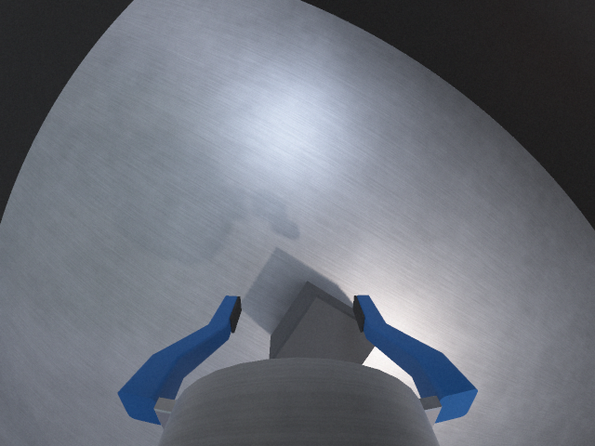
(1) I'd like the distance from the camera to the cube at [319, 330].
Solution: 17.3 cm.
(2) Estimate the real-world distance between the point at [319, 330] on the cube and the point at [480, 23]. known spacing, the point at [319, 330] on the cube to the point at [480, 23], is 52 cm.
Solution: 52 cm.
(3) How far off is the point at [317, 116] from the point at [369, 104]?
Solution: 5 cm.
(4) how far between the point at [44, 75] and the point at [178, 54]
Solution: 175.3 cm.
